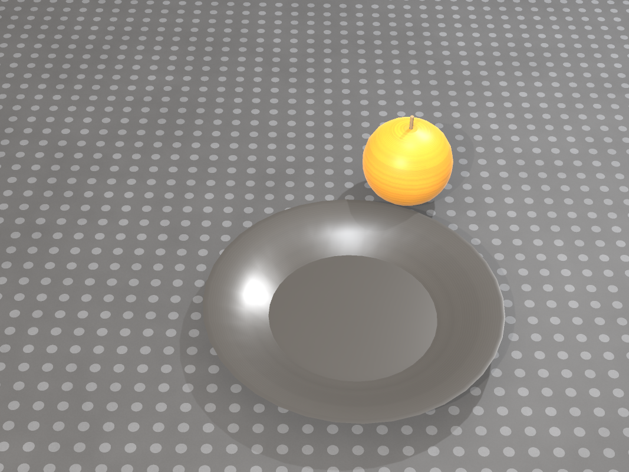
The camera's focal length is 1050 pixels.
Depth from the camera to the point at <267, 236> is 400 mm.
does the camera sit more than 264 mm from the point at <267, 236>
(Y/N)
Y
